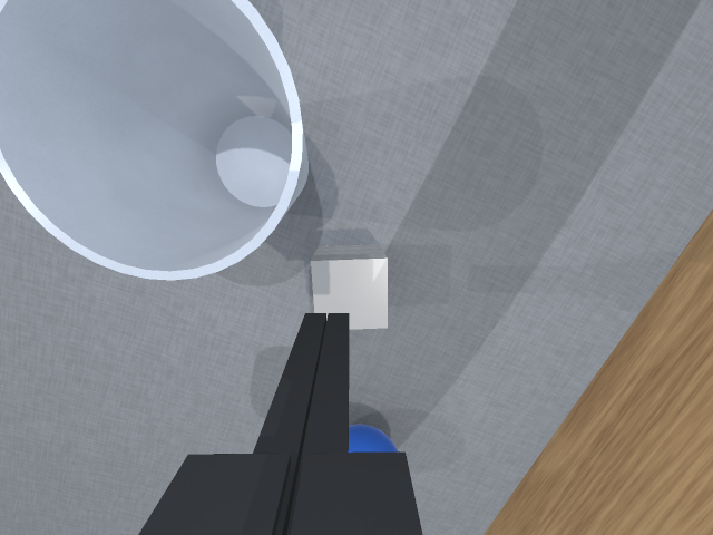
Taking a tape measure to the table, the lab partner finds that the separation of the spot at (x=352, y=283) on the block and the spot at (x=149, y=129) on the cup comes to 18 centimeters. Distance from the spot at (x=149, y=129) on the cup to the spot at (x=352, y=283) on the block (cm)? 18 centimeters
